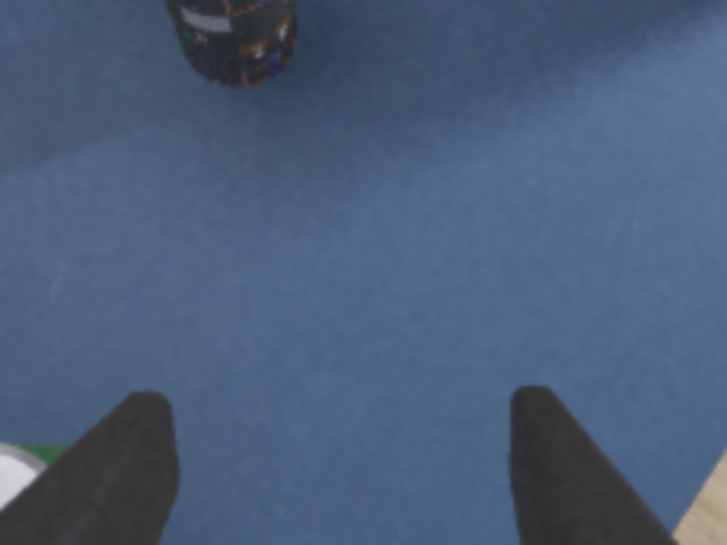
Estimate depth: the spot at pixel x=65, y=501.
Depth: 0.096 meters.
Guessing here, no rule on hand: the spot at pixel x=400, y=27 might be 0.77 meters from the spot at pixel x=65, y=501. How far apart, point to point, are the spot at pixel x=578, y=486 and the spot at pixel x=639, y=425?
0.422 meters
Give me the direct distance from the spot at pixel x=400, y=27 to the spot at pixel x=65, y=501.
Roughly 0.47 meters in a straight line.
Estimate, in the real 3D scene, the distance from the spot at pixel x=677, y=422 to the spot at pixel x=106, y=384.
Estimated: 0.306 meters.
